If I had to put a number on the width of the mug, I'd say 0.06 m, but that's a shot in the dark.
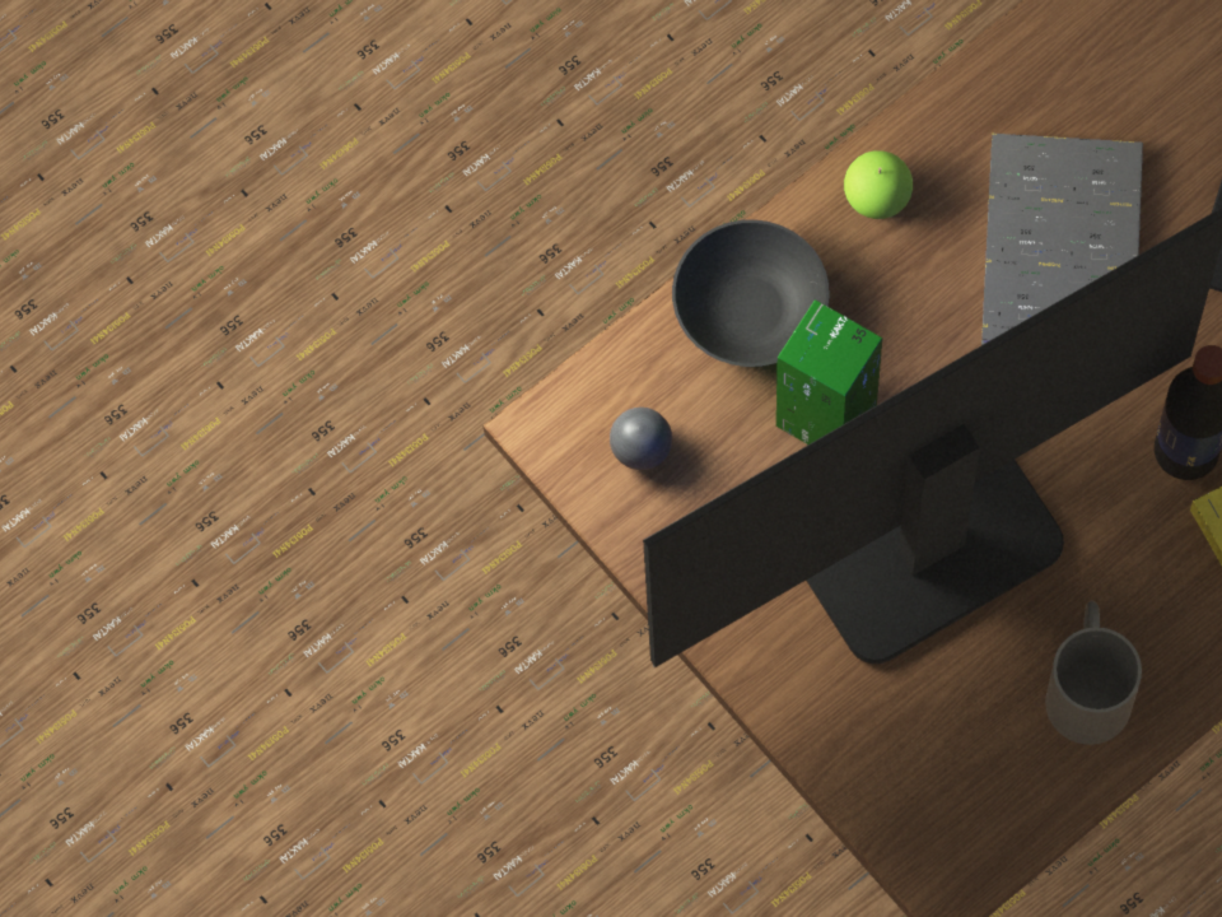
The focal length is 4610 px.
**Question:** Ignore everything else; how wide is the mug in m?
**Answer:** 0.08 m.

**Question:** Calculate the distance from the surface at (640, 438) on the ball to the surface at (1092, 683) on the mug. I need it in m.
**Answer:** 0.46 m.

